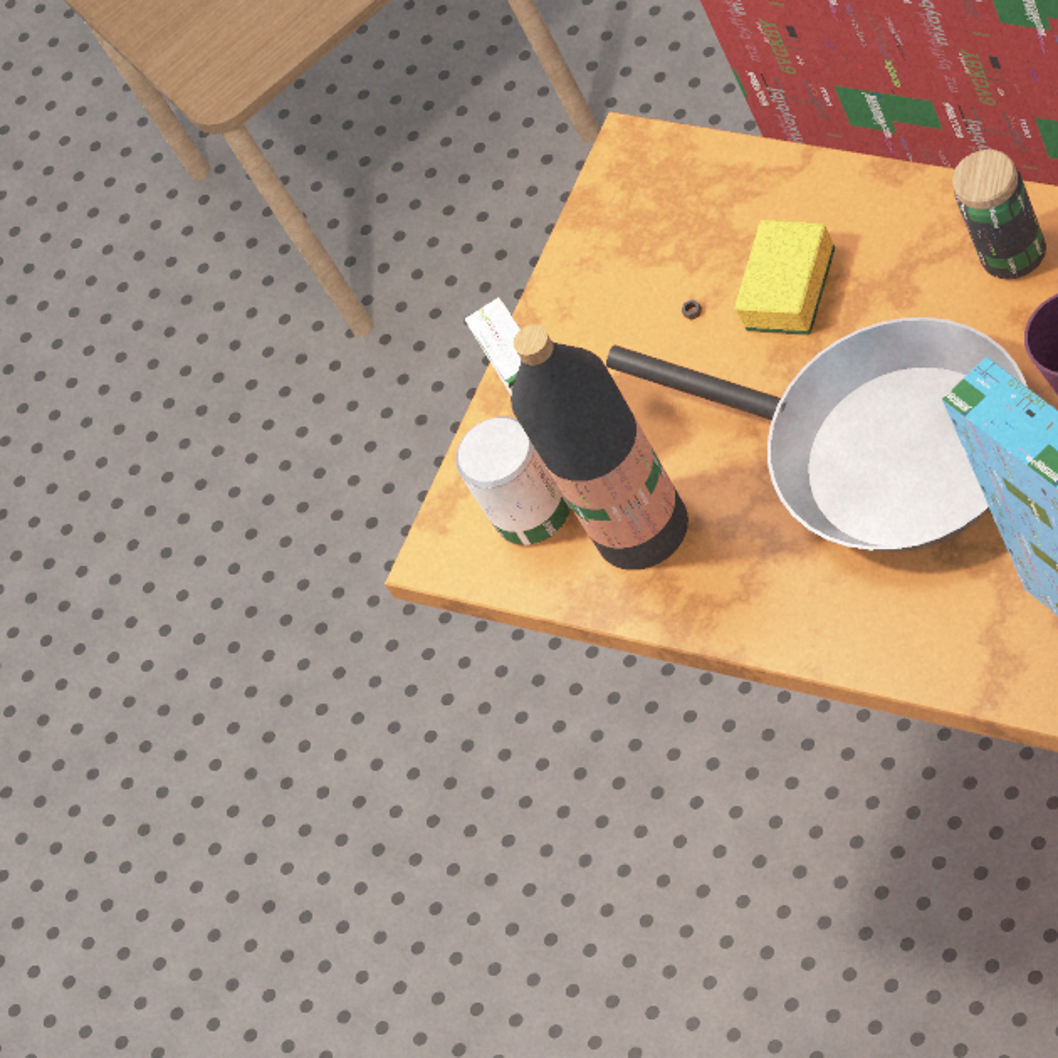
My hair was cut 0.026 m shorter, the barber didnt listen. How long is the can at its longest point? 0.12 m.
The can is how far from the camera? 3.28 m.
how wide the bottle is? 0.08 m.
